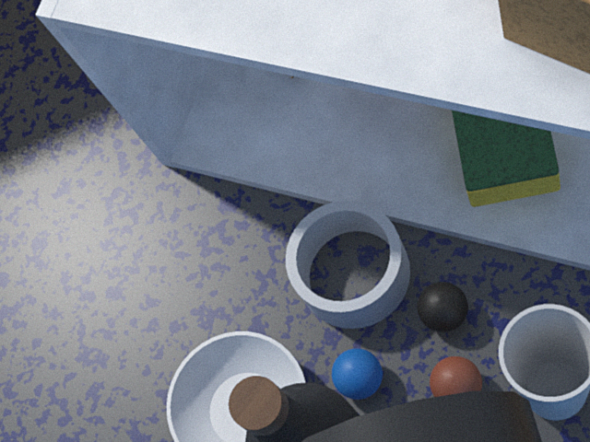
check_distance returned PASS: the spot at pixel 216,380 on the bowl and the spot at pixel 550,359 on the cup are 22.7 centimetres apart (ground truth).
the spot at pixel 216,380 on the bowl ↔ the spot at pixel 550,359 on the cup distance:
22.7 centimetres
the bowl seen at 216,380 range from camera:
82.6 centimetres
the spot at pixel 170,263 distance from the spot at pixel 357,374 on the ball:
17.7 centimetres
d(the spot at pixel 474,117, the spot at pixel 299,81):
14.7 centimetres
